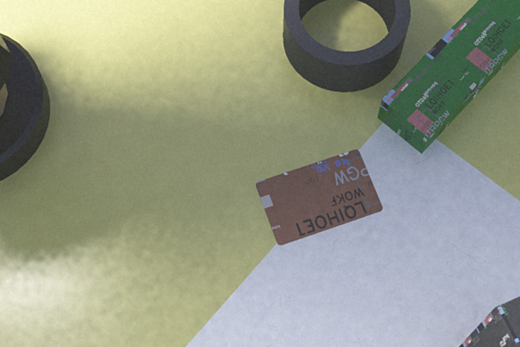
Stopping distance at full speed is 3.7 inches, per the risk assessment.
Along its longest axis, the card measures 3.4 inches.
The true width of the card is 2.1 inches.
